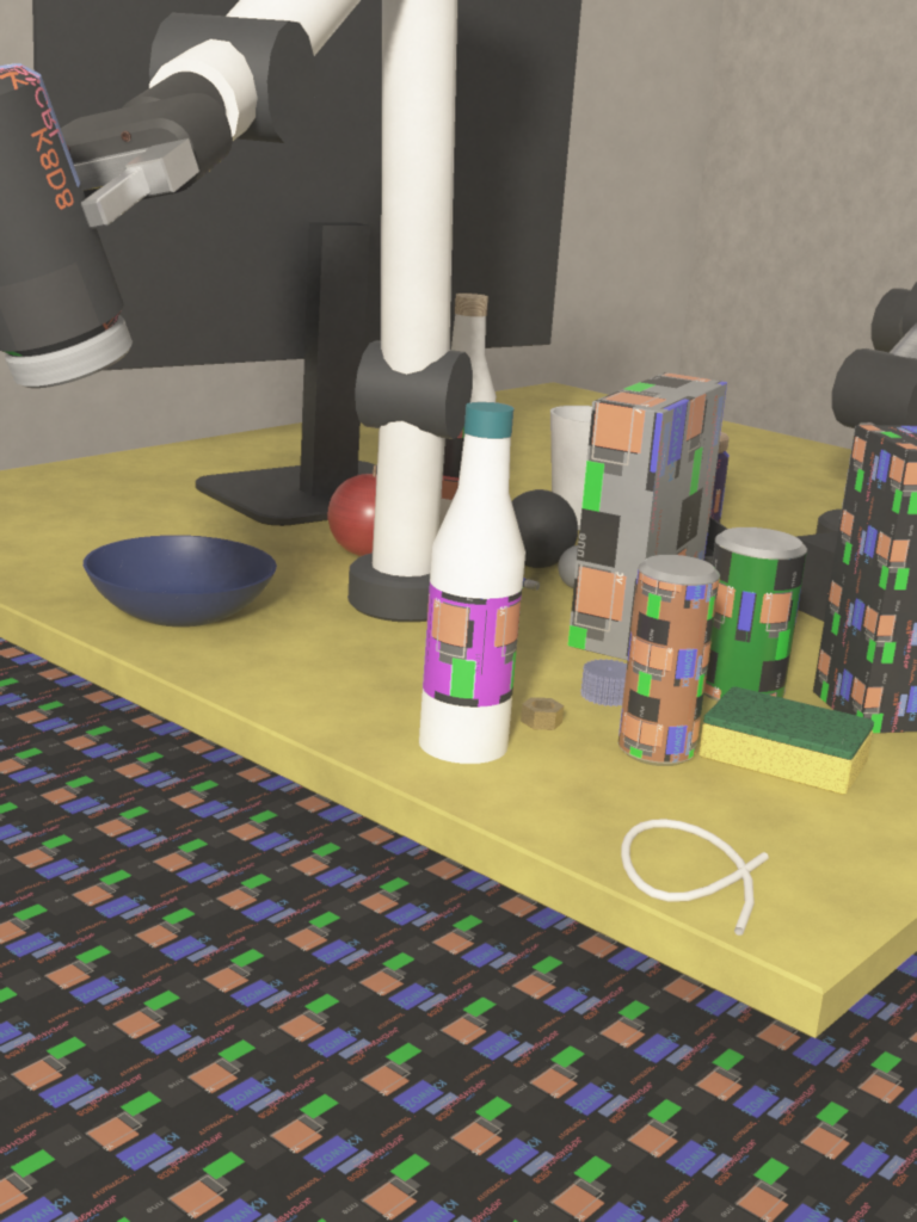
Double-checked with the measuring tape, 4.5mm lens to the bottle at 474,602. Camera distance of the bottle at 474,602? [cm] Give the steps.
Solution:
4.5mm can't be right, so I'll go by the picture.
Physical size: about 23.5 cm
Edge pixels: (461, 761), (491, 402)
Size in pixels = sqrt((491 - 461)^2 + (761 - 402)^2) = 360 px
Focal length: about 1500 px
Depth = focal length * physical size / size in pixels = 1500 * 23.5 / 360 = 97.9 cm
